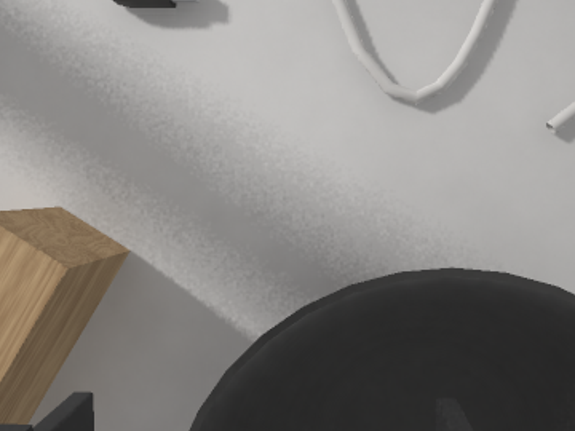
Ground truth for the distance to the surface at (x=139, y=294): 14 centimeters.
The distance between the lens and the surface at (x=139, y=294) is 14 centimeters.
